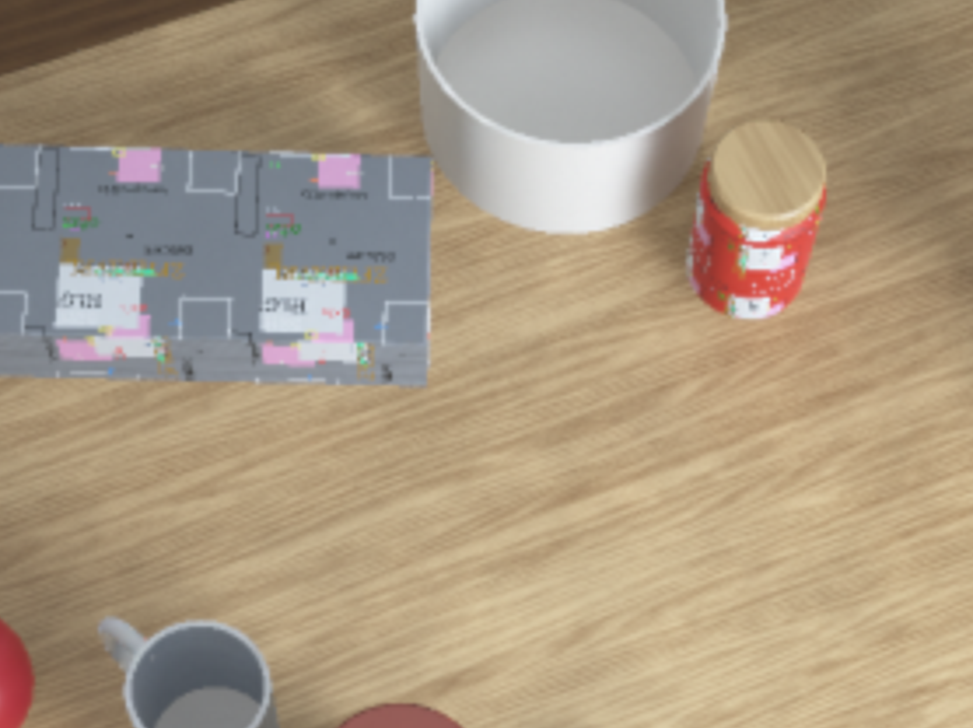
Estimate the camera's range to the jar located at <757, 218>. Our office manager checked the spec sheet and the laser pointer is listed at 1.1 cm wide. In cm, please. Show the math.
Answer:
True size: about 6.3 cm
Endpoints: (699, 204), (814, 233)
Apparent size = sqrt((814 - 699)^2 + (233 - 204)^2) = 119 px
Focal length: about 2520 px
Distance from the camera = focal length * true size / apparent size = 2520 * 6.3 / 119 = 133.4 cm
